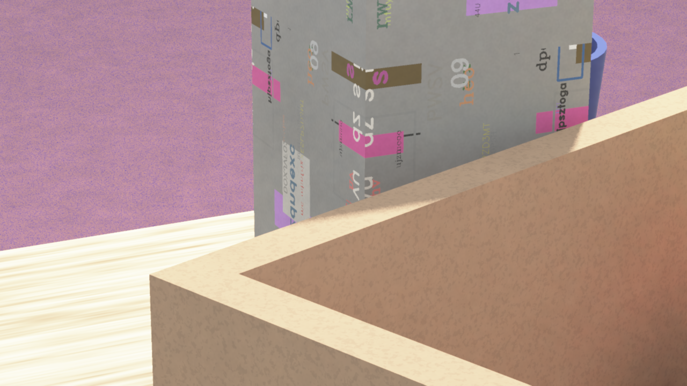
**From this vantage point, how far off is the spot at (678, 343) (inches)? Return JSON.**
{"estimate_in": 19.8}

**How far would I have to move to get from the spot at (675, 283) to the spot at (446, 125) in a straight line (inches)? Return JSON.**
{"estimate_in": 3.4}

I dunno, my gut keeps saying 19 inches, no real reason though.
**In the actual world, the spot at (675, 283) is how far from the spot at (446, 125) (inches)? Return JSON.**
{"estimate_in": 3.4}

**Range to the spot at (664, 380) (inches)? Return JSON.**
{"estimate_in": 19.8}

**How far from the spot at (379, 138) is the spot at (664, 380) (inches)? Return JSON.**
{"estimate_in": 4.6}

